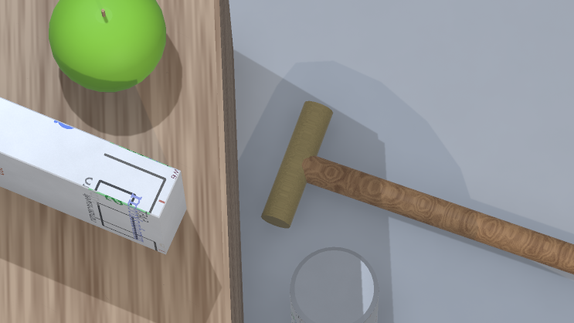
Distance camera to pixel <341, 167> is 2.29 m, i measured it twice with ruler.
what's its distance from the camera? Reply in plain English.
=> No need to estimate: it's 2.29 m.
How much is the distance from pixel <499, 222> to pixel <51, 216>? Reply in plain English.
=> 0.48 m
